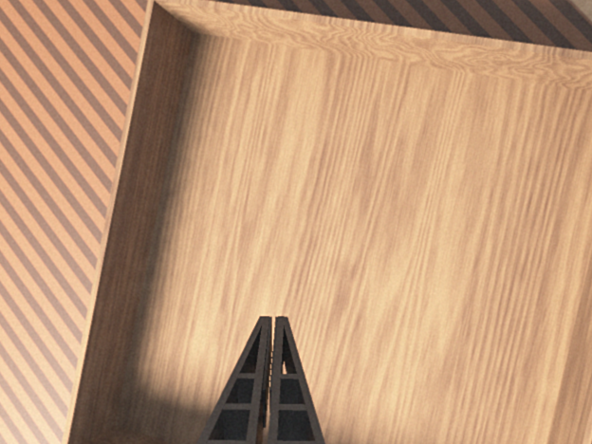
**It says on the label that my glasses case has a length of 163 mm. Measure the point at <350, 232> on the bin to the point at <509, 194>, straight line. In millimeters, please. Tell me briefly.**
89 mm or so.

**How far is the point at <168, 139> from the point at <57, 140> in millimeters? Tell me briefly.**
~83 mm

